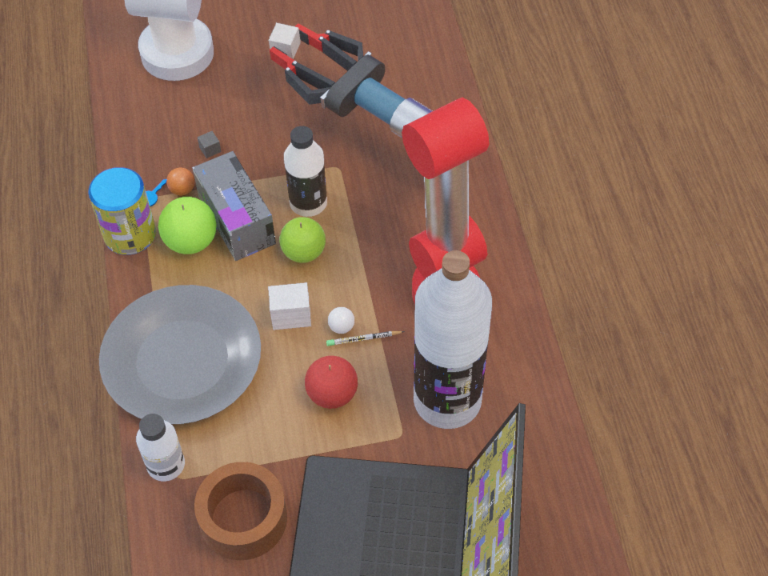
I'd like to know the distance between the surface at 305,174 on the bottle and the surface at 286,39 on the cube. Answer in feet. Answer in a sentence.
My estimate is 0.7 feet.

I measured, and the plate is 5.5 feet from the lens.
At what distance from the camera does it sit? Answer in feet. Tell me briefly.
Depth: 5.5 feet.

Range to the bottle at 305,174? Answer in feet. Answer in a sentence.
The camera is 5.7 feet from the bottle at 305,174.

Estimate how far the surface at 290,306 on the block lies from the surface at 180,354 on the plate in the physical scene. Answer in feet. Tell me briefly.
0.5 feet

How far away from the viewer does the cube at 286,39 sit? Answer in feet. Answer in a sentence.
The camera is 5.9 feet from the cube at 286,39.

